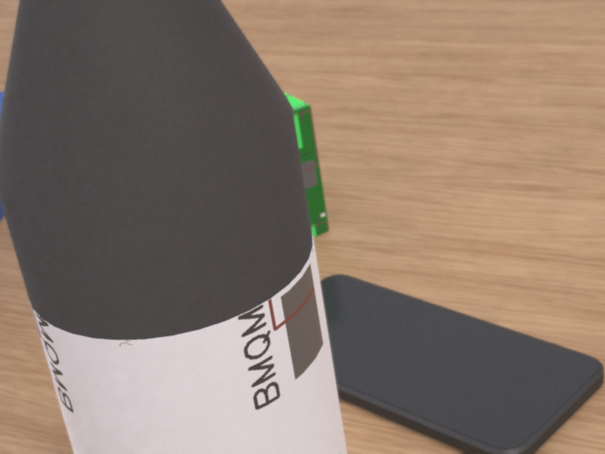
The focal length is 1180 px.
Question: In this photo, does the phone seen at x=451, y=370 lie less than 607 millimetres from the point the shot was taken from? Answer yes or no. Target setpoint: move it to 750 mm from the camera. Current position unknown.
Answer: Yes

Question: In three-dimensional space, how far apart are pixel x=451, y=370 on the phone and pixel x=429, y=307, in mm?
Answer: 50 millimetres

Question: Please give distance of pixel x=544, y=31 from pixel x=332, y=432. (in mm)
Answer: 579 millimetres

